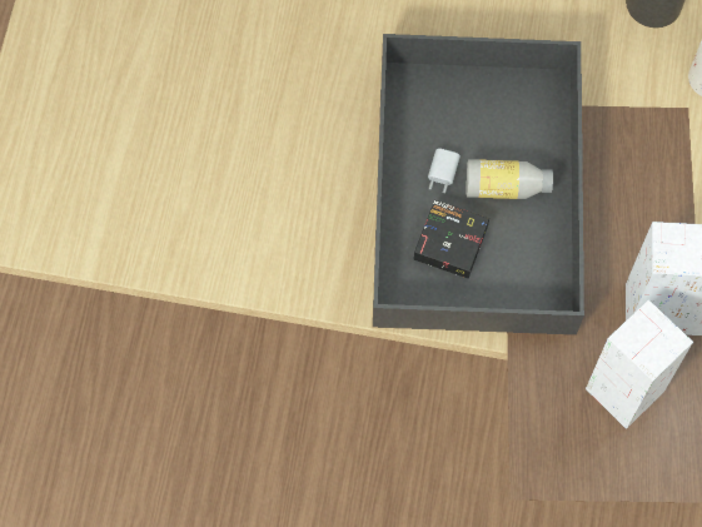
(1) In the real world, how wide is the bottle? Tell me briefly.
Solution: I'd say 5 centimetres.
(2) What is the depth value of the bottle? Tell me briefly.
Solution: Estimated at 232 centimetres.
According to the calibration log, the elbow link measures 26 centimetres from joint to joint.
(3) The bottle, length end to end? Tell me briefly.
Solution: Somewhere around 11 centimetres.
